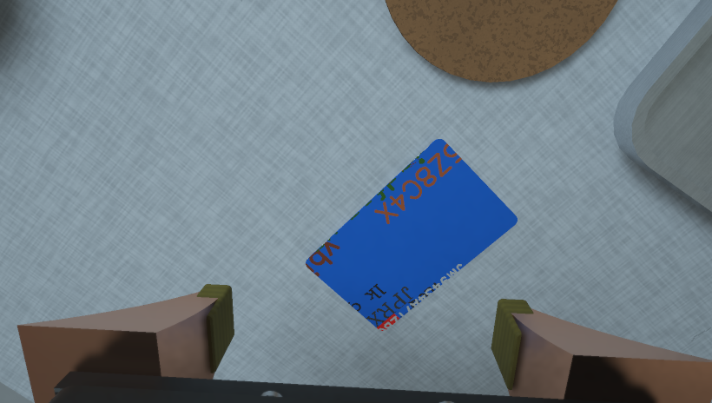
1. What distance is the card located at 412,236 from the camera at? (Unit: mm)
204
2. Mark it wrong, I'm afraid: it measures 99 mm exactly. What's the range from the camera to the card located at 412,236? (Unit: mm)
99
